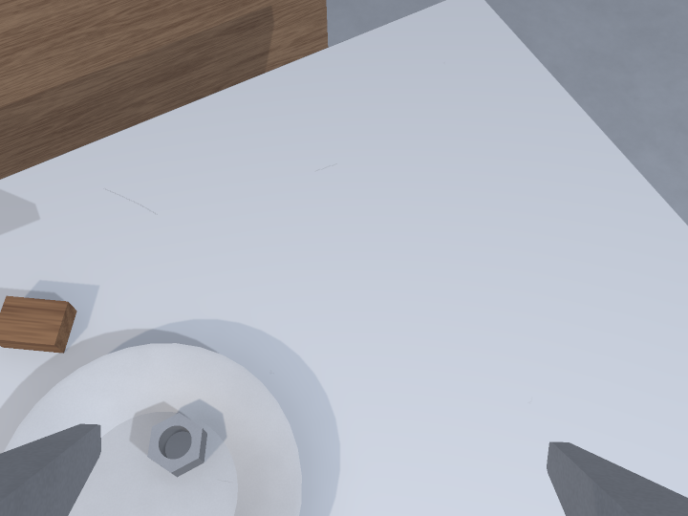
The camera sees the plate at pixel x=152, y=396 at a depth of 349mm.
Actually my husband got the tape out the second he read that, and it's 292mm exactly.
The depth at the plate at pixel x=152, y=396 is 292mm.
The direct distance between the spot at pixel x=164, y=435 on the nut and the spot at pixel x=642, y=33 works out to 1146mm.
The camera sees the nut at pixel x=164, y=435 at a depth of 280mm.
